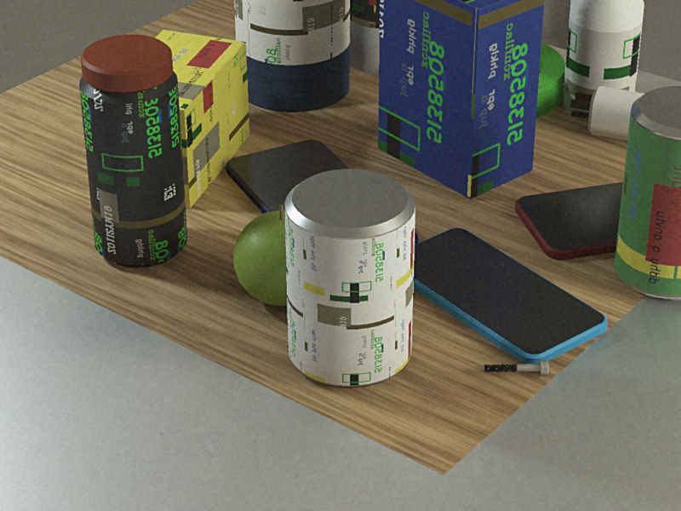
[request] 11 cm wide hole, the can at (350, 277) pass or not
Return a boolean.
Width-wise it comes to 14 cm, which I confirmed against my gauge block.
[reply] False
